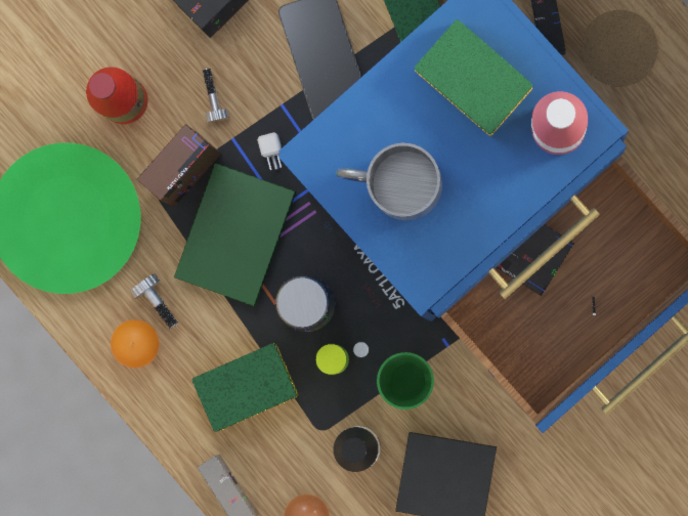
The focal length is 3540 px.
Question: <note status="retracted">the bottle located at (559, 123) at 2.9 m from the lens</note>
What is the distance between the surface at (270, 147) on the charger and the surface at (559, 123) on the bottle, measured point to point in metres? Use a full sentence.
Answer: The surface at (270, 147) on the charger and the surface at (559, 123) on the bottle are 0.74 m apart.

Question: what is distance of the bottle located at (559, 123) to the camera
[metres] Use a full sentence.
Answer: Seen from the camera, the bottle located at (559, 123) lies at a depth of 3.72 m.

